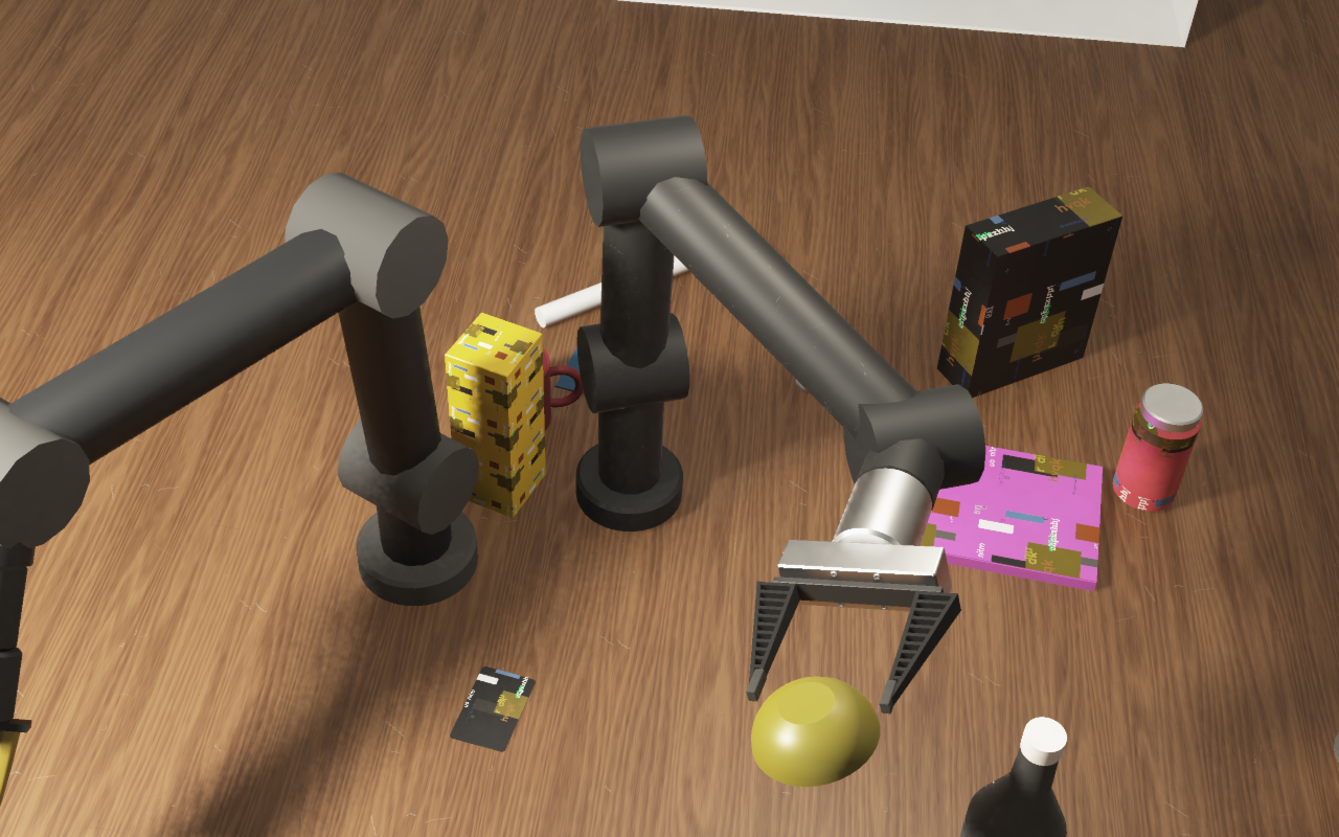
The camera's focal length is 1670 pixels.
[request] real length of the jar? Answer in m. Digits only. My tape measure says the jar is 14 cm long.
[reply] 0.14
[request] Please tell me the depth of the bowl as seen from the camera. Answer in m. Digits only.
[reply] 1.141
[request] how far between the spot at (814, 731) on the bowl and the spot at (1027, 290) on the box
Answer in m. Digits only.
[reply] 0.804
